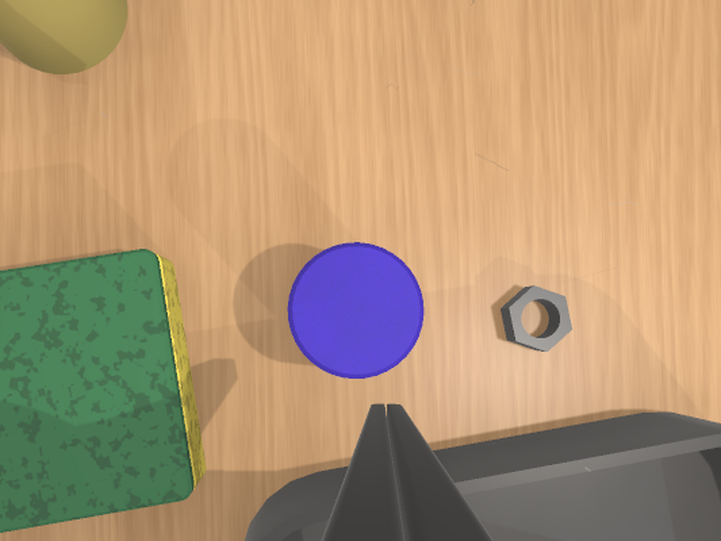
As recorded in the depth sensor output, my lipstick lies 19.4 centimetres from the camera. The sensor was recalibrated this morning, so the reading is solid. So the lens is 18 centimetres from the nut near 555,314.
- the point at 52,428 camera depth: 14.8 centimetres
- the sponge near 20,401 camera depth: 14.8 centimetres
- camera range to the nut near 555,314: 18 centimetres
